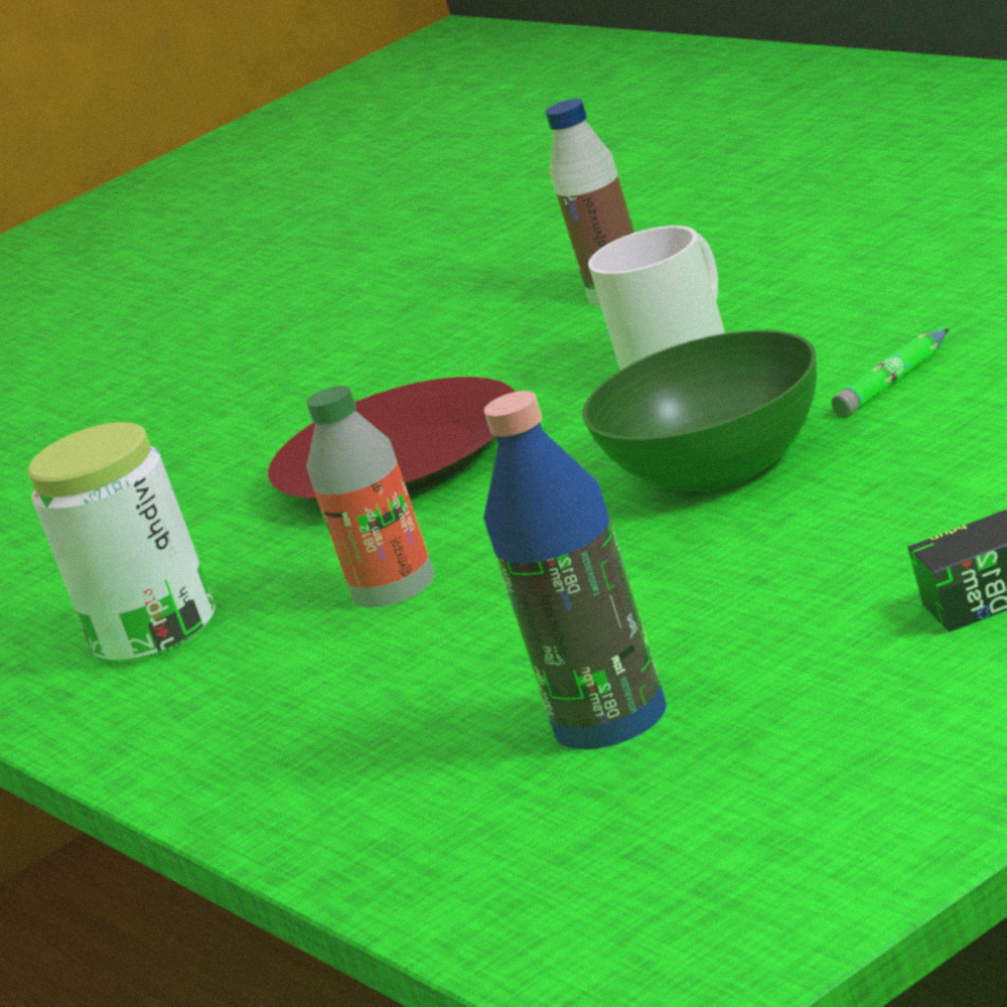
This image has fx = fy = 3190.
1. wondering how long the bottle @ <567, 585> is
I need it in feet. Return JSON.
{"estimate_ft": 0.7}
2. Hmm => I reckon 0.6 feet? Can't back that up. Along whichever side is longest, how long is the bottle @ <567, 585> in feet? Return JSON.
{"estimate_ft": 0.7}
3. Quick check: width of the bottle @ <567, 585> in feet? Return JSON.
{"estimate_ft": 0.2}
